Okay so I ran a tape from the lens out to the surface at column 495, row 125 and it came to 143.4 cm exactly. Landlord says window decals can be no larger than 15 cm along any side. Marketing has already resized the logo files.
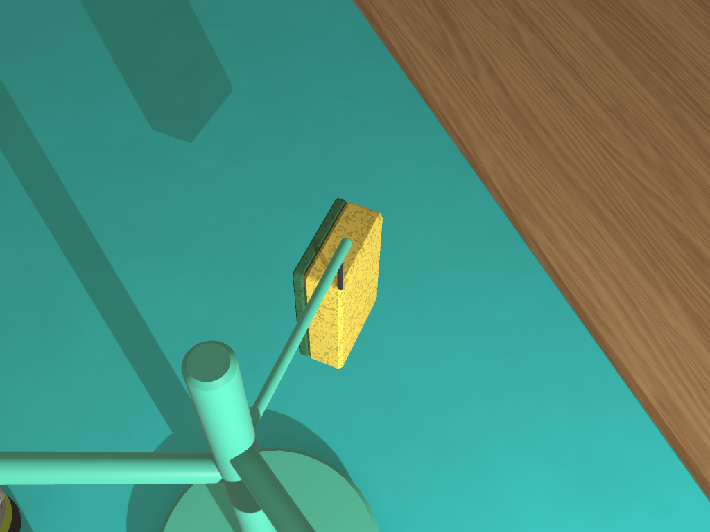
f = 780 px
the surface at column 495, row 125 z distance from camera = 143.4 cm
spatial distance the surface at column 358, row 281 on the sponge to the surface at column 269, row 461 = 13.6 cm
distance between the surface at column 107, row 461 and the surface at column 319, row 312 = 13.3 cm
